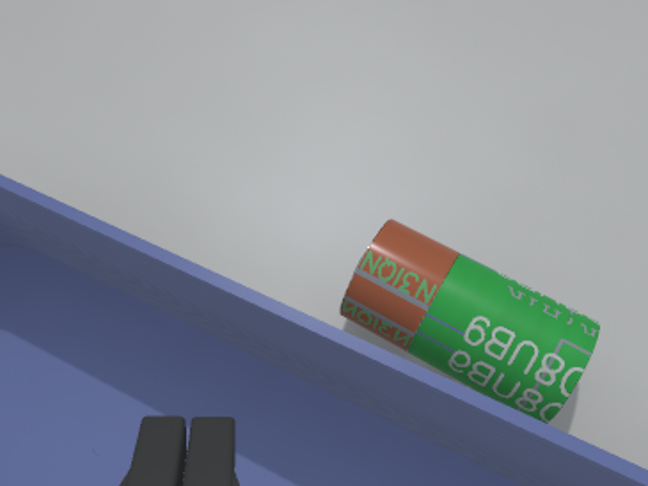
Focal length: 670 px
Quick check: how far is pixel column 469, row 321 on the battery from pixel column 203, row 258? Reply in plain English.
About 72 mm, straight-line.
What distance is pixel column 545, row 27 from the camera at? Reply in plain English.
Roughly 209 mm from the viewpoint.
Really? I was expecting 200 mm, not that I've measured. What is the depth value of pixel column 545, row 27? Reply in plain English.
Estimated at 209 mm.
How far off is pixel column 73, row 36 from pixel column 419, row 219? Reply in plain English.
About 124 mm, straight-line.
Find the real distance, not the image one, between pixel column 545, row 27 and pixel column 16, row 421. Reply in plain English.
Around 185 mm.
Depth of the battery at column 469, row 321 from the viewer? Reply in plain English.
It's roughly 144 mm from the lens.
